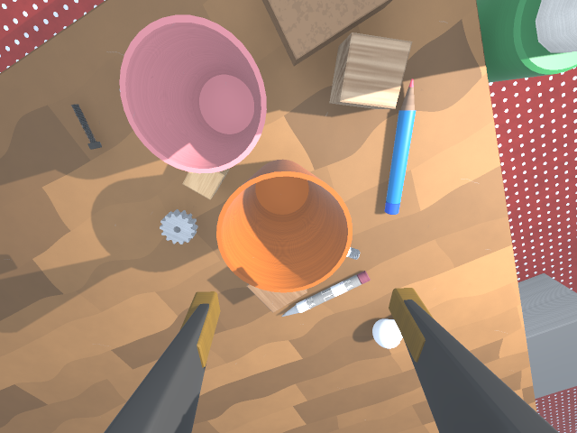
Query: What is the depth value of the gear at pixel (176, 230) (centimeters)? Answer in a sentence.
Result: The range from the camera to the gear at pixel (176, 230) is 27 centimeters.
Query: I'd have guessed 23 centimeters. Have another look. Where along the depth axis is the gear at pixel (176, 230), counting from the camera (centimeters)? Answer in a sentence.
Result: Seen from the camera, the gear at pixel (176, 230) lies at a depth of 27 centimeters.
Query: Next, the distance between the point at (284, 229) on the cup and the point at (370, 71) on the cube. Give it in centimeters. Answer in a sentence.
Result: Going straight from the point at (284, 229) on the cup to the point at (370, 71) on the cube covers 15 centimeters.
